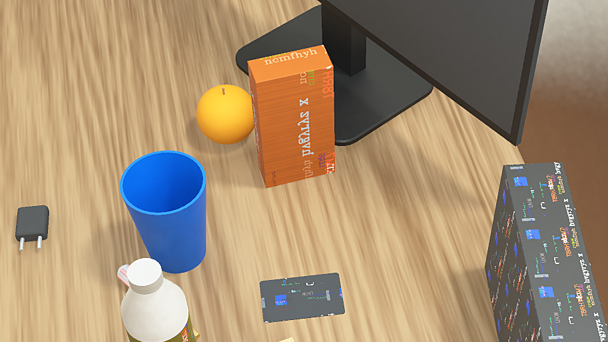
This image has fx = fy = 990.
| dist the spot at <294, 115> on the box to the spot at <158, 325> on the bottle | 30.3 centimeters |
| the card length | 8.5 centimeters |
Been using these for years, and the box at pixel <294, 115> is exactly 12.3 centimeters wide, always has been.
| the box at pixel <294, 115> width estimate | 12.3 centimeters |
